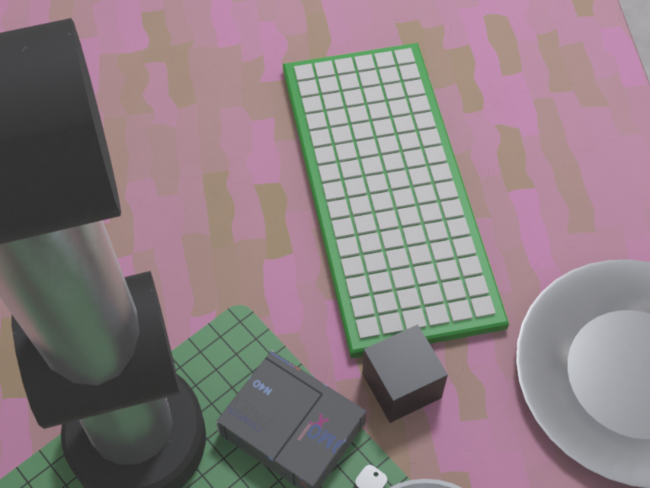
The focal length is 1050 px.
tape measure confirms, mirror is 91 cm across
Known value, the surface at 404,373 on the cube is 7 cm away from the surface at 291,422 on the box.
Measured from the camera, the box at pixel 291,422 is 60 cm away.
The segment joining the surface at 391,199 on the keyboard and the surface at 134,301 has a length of 25 cm.
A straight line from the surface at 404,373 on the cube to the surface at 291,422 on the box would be 7 cm long.
